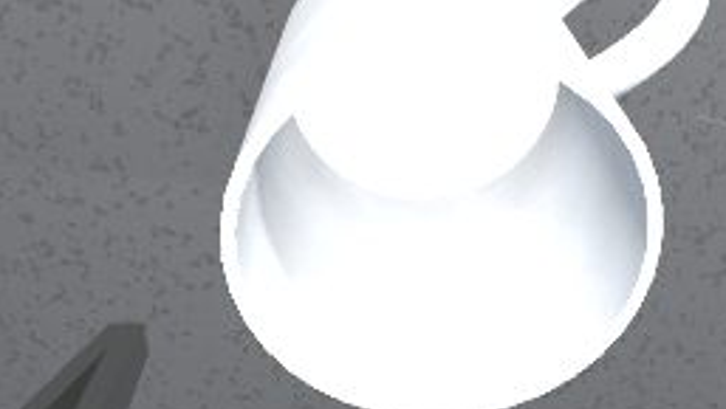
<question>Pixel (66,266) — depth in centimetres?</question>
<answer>approximately 30 centimeters</answer>
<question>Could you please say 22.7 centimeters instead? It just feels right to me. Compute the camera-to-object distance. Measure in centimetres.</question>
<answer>approximately 30 centimeters</answer>
